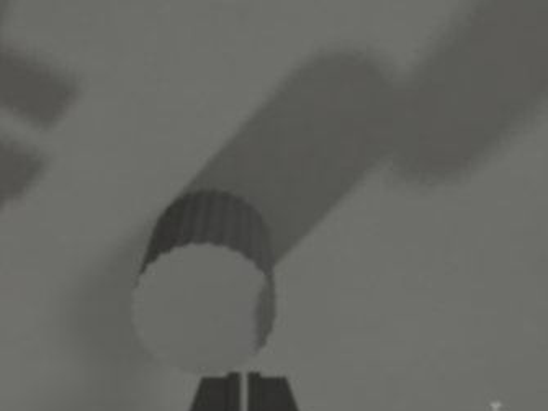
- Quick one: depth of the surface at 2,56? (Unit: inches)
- Seen from the camera, the surface at 2,56 lies at a depth of 4.8 in.
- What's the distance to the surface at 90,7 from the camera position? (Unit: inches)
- Seen from the camera, the surface at 90,7 lies at a depth of 4.7 in.
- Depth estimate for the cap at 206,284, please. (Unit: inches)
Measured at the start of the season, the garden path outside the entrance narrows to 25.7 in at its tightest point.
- The camera sees the cap at 206,284 at a depth of 4.2 in.
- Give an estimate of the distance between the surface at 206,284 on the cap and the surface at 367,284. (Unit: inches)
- The Euclidean distance from the surface at 206,284 on the cap to the surface at 367,284 measures 1.4 in.
